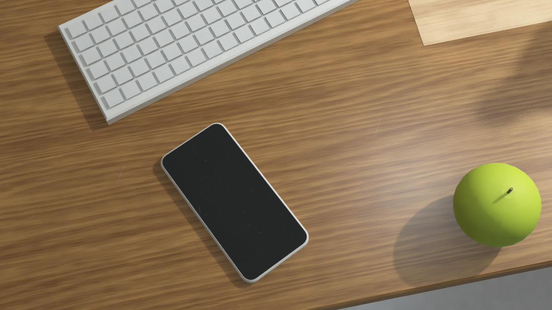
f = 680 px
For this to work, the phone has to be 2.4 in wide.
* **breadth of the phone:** 3 in.
